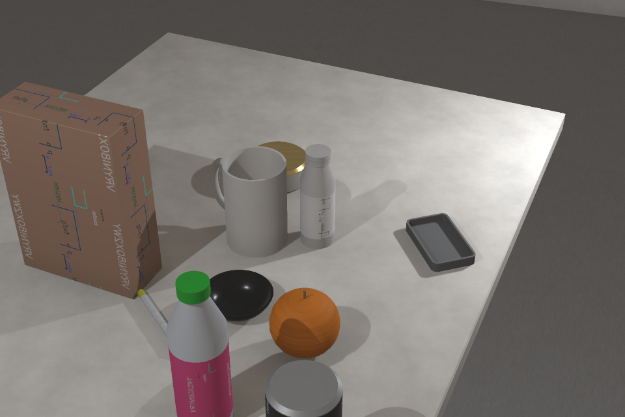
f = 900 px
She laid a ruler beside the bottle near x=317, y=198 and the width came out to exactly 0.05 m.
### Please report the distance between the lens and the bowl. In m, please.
1.26 m

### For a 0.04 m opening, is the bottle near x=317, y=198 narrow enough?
no

